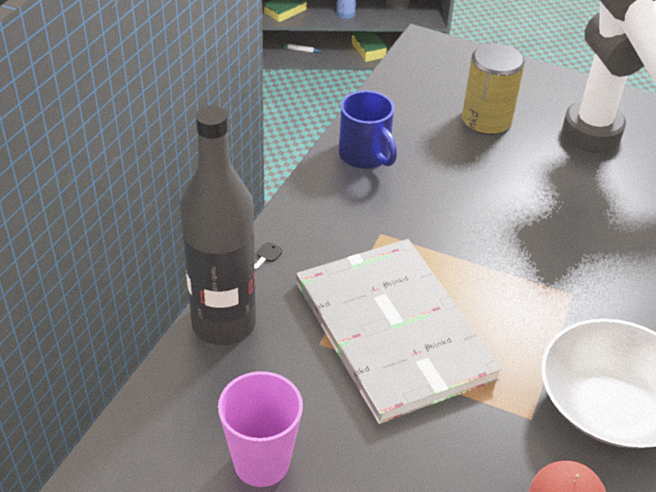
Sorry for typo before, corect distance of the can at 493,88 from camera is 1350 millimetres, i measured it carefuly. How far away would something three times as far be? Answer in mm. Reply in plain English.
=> Going by the figure you gave, it's 4050 millimetres.
